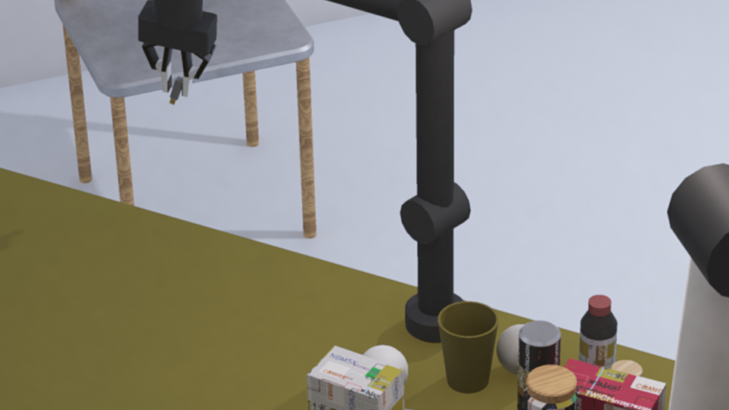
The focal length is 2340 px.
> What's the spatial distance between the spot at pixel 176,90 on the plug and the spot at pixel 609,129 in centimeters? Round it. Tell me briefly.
Somewhere around 199 centimeters.
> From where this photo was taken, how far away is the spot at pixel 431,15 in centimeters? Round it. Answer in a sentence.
Its depth is about 286 centimeters.
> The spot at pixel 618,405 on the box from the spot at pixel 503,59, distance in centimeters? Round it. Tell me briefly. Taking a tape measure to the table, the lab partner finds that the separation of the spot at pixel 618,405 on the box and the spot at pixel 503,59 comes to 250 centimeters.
Straight line: 250 centimeters.
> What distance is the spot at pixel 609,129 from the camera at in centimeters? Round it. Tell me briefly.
Depth: 498 centimeters.
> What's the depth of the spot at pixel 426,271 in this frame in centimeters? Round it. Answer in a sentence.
That's 297 centimeters.
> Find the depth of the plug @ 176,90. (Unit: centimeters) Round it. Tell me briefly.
325 centimeters.
